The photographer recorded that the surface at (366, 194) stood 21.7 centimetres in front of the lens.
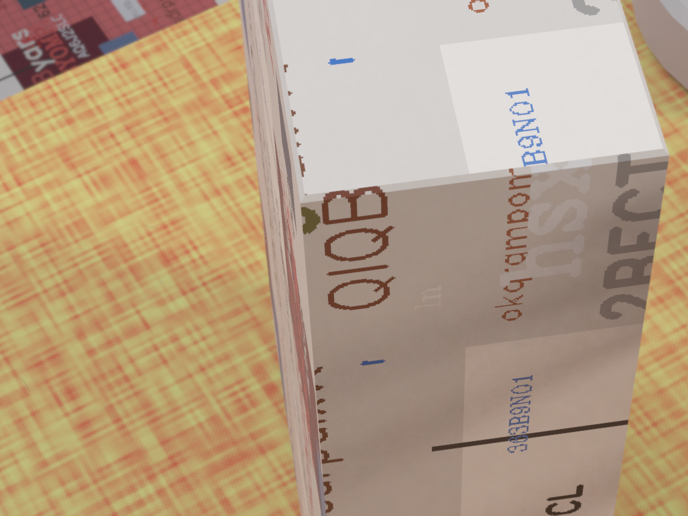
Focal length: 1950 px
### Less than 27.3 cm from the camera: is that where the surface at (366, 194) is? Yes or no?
Yes

